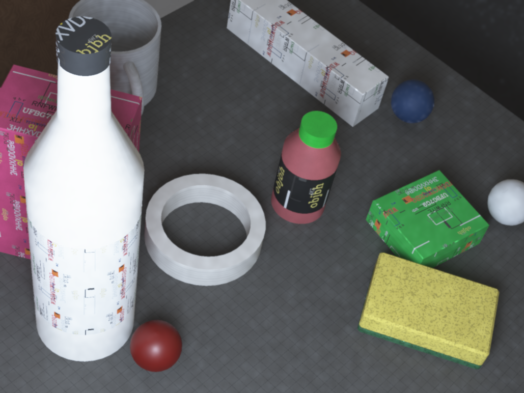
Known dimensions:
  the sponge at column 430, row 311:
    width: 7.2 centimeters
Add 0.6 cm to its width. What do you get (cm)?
7.8 cm
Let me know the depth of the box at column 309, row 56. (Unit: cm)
roughly 93.7 cm
